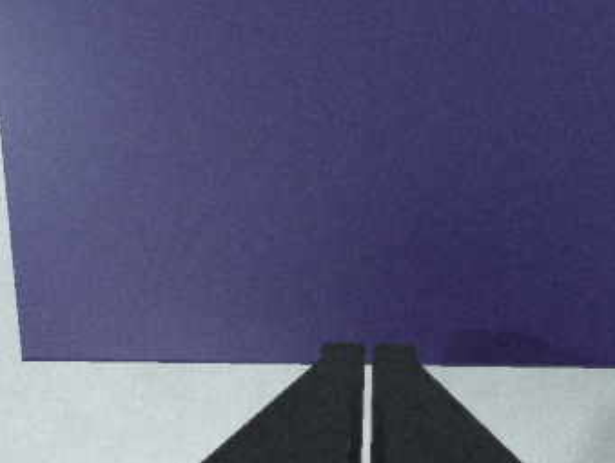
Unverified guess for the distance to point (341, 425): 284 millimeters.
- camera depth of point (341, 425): 99 millimeters
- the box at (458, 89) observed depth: 128 millimeters
